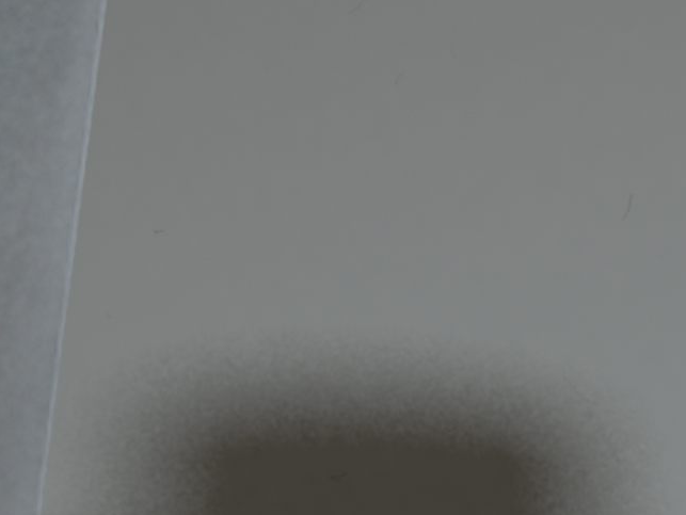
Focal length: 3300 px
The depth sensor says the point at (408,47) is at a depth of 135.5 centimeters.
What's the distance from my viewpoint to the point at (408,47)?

135.5 centimeters

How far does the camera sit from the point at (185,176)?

128.2 centimeters

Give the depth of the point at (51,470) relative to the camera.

114.1 centimeters

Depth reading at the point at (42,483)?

58.4 centimeters

